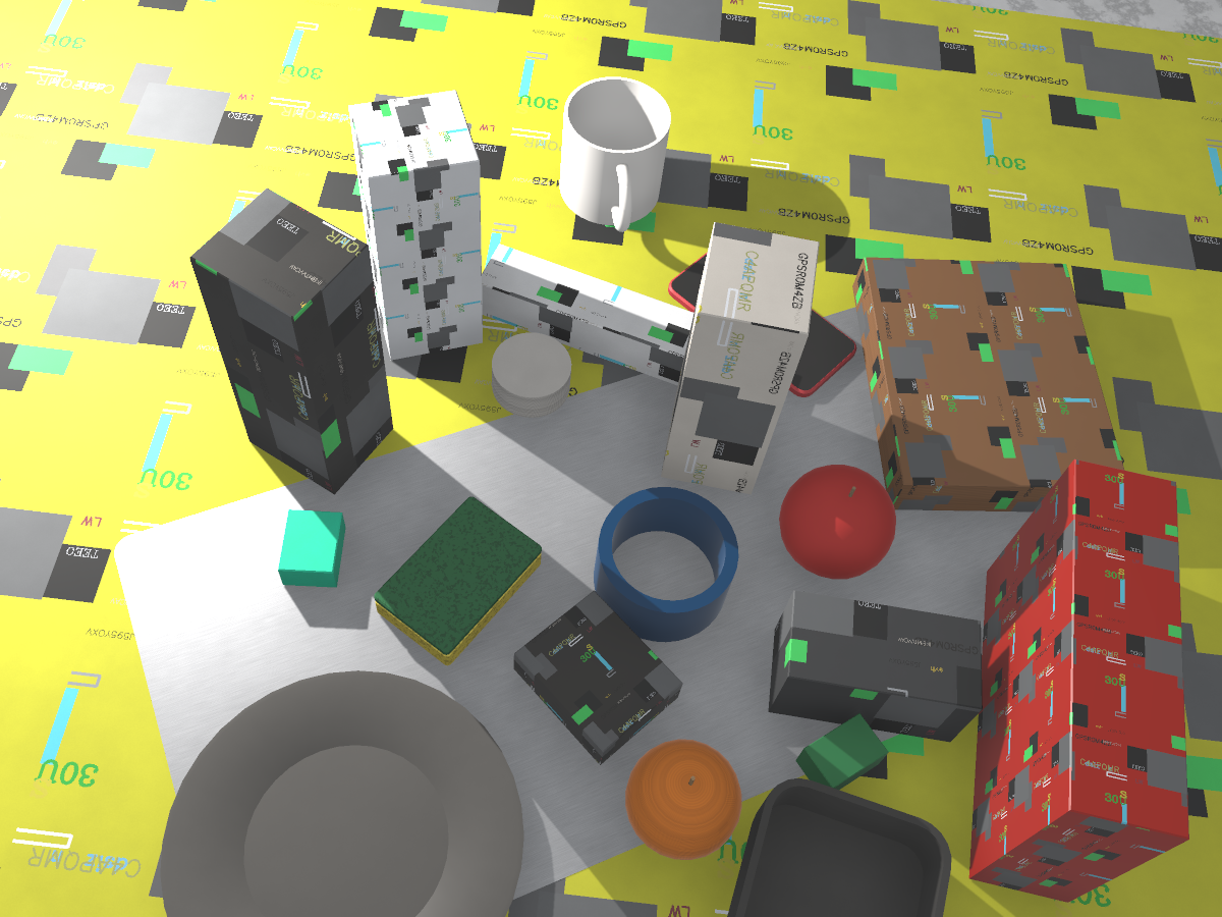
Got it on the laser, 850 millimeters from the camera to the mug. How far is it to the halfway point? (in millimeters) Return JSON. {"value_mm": 425}
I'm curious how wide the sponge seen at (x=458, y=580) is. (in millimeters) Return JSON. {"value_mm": 60}
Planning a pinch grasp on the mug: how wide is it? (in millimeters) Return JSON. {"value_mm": 71}
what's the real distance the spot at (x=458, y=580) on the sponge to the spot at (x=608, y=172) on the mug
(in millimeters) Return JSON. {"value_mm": 316}
